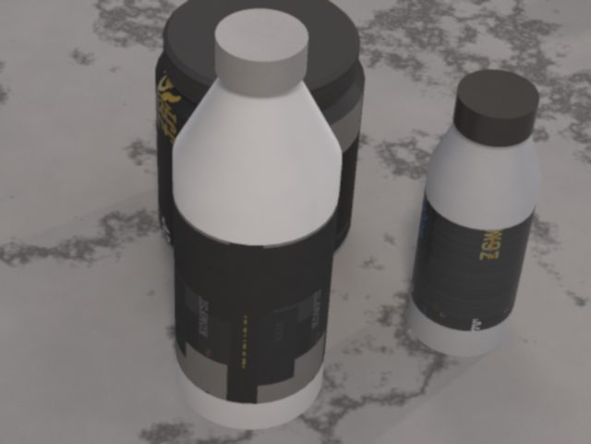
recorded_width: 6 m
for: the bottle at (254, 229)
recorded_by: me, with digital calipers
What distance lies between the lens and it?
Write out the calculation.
6 m can't be right, so I'll go by the picture.
Physical span: about 5.7 cm
Edges: (174, 218), (336, 218)
Span in the image = 336 - 174 = 162 px
Focal length: about 1390 px
Depth = focal length * physical span / span in the image = 1390 * 5.7 / 162 = 48.9 cm
